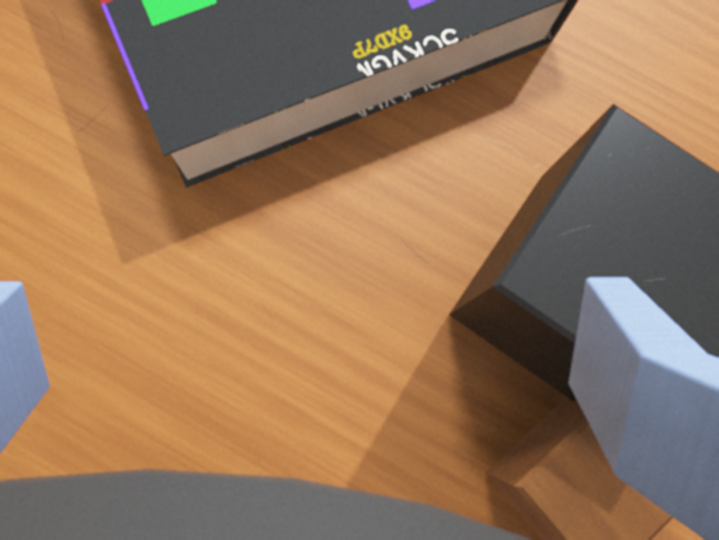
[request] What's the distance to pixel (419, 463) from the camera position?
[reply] 18.8cm
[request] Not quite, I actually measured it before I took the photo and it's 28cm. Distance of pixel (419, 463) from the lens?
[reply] 28cm
